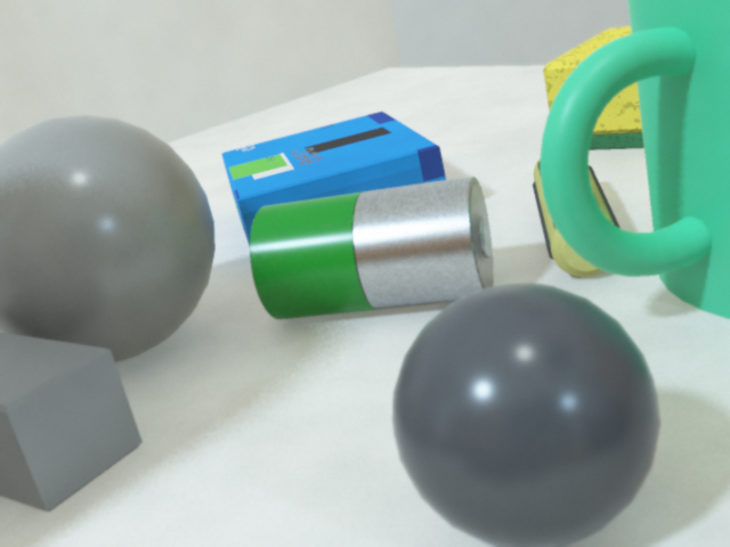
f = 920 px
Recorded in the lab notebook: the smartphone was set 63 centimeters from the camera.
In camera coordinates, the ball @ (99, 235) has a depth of 22.5 centimeters.
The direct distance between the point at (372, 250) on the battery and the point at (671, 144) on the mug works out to 7.7 centimeters.
